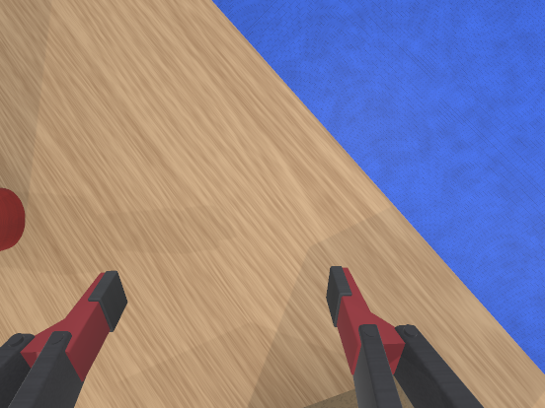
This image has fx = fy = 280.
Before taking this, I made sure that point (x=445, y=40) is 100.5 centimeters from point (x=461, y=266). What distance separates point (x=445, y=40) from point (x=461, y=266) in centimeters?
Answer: I get 100.5 centimeters.
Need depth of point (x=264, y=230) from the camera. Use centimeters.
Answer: The camera is 27.5 centimeters from point (x=264, y=230).
